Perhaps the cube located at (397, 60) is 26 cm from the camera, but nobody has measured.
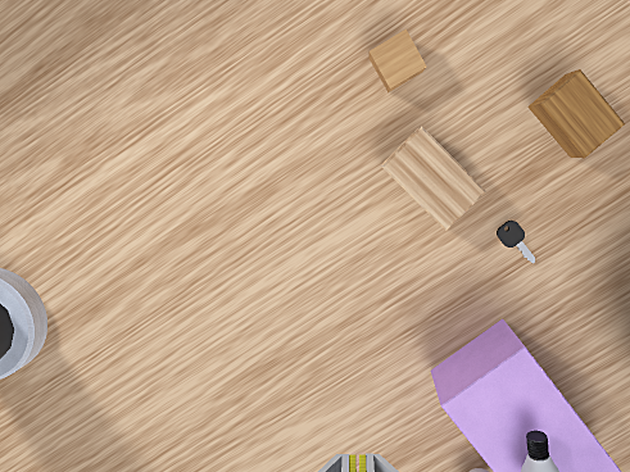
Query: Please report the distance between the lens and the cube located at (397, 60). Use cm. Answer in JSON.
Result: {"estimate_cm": 35.4}
